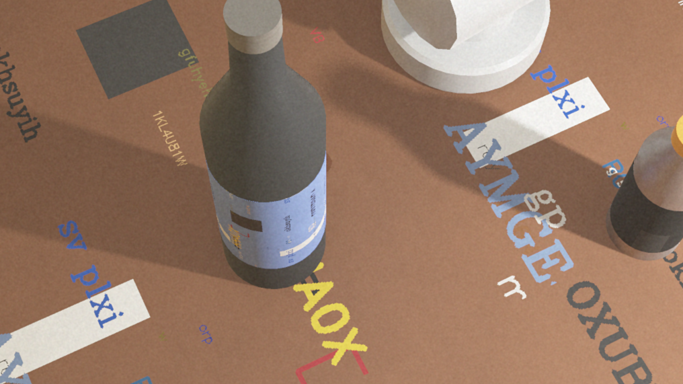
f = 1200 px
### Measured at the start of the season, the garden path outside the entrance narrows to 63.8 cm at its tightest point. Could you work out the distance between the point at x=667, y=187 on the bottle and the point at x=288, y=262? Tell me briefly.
Somewhere around 25.9 cm.

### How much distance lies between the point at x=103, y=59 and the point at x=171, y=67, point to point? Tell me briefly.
About 5.5 cm.

